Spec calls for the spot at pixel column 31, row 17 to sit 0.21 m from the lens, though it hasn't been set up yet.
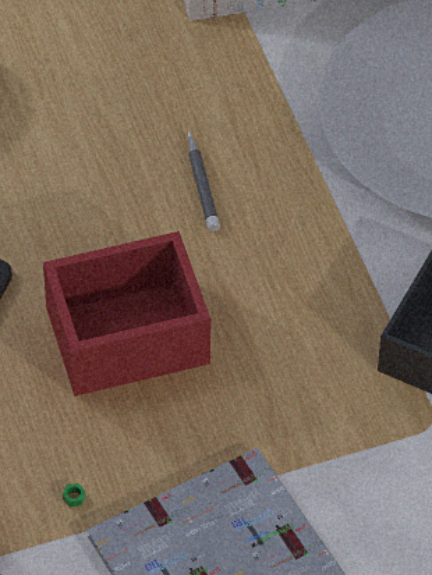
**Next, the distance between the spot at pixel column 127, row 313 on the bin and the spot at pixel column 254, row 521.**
~0.18 m

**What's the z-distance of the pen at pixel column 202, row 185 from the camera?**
~1.88 m

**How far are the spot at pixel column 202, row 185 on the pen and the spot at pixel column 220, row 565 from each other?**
~0.3 m

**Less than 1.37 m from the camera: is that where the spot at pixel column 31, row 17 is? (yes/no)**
no

